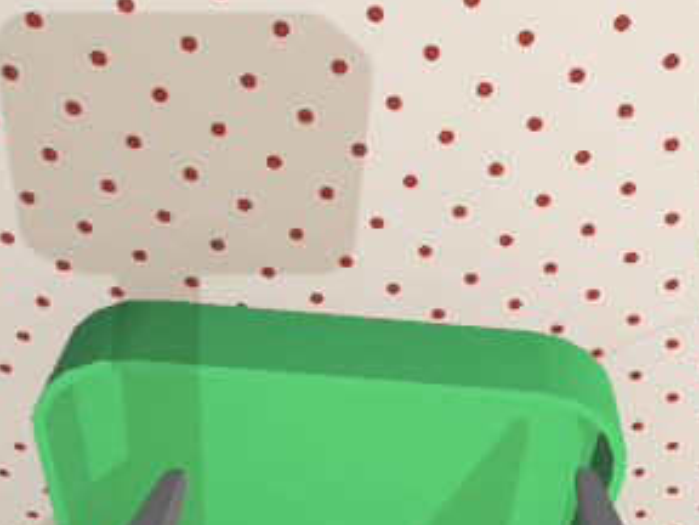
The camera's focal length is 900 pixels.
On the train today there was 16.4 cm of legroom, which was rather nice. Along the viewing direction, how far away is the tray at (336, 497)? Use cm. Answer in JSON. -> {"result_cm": 21}
